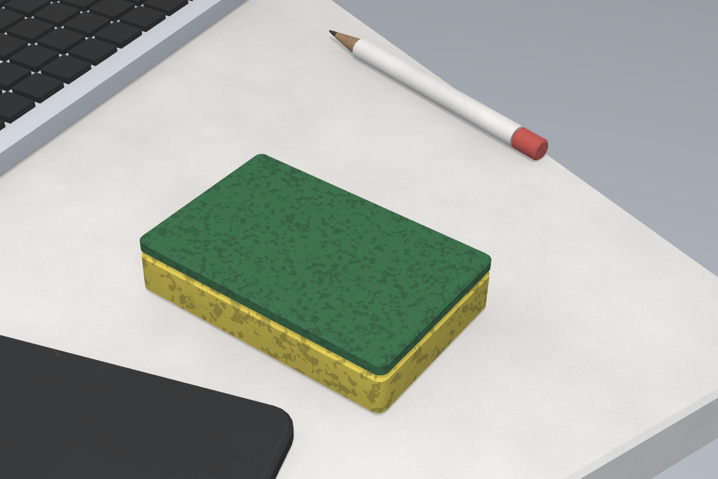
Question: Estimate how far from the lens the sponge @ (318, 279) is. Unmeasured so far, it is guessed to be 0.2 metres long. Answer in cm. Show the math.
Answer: Real size: about 11.3 cm
Edge pixels: (189, 202), (449, 343)
Apparent size = sqrt((449 - 189)^2 + (343 - 202)^2) = 296 px
Focal length: about 1170 px
Distance = focal length * real size / apparent size = 1170 * 11.3 / 296 = 44.7 cm
